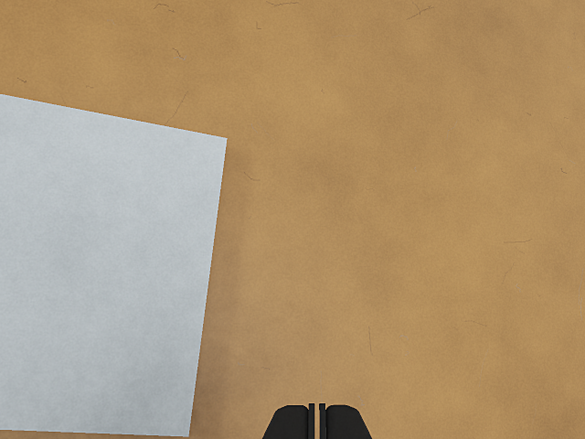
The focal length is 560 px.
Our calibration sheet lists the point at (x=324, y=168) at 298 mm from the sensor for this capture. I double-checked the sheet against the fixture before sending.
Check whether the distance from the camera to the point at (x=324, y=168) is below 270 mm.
no
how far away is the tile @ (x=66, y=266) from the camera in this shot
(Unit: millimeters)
243 mm
